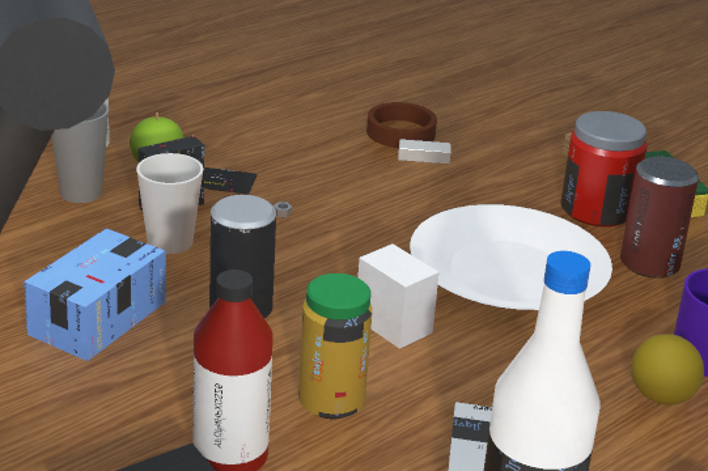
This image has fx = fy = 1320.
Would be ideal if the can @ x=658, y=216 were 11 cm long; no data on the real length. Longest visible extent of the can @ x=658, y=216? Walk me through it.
Depth ~ 145.1 cm
Edges: (646, 276), (670, 157)
Span in the image = sqrt((670 - 646)**2 + (276 - 157)**2) = 121 px
True span = depth * span in the image / focal length = 145.1 * 121 / 1320 = 13.3 cm
